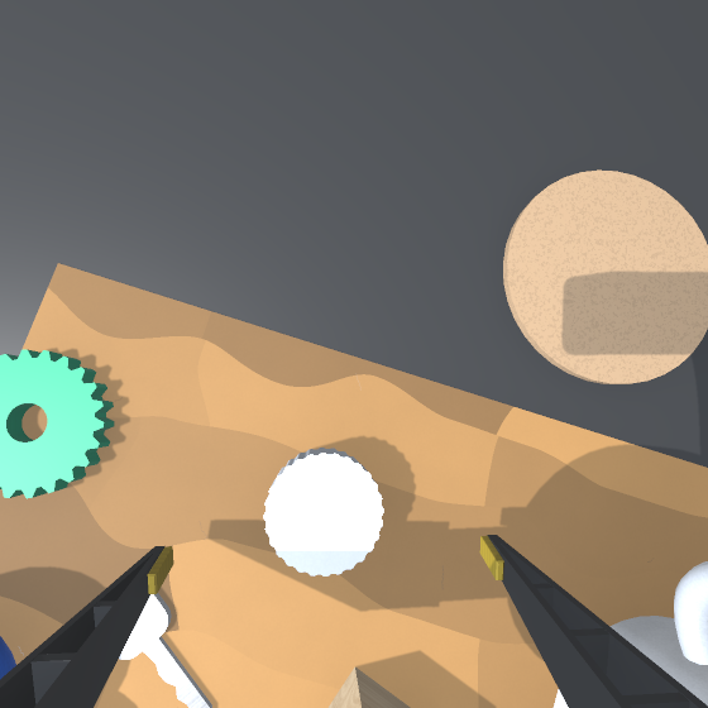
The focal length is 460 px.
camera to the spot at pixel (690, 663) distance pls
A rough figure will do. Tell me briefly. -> Roughly 0.14m.
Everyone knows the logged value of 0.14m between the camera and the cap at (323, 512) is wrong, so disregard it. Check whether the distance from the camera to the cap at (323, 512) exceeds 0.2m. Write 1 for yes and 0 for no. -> 0
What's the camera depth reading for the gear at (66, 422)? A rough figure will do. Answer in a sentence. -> It's about 0.16m away.
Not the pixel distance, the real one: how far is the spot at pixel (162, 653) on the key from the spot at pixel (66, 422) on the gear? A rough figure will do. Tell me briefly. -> Somewhere around 0.08m.
